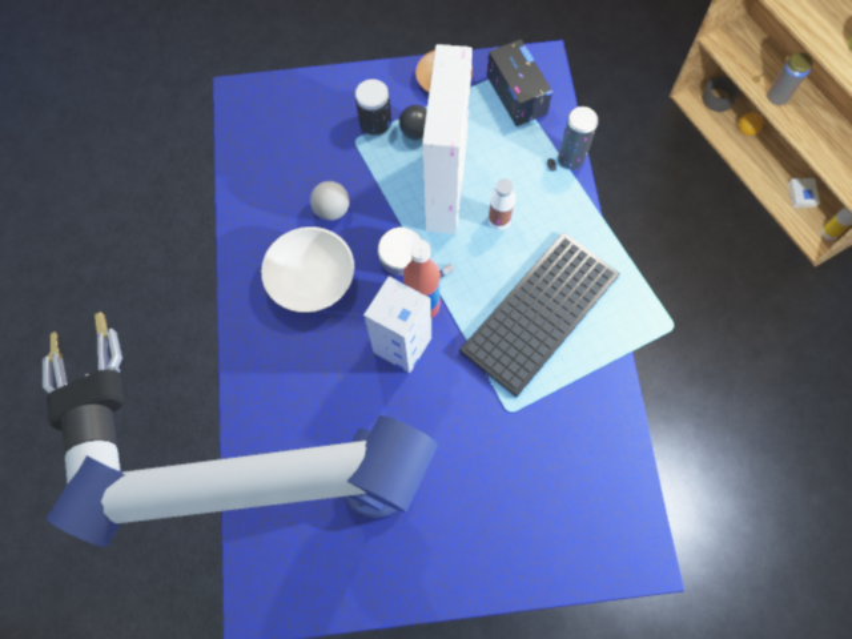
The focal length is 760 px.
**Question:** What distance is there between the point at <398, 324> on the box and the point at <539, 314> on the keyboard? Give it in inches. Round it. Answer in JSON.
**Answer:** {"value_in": 12}

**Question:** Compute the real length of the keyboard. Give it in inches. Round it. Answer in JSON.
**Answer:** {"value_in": 12}

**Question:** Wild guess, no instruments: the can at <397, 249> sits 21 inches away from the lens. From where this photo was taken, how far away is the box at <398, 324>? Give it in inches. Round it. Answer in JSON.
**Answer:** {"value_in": 46}

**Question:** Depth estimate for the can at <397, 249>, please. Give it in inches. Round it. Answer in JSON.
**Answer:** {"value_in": 54}

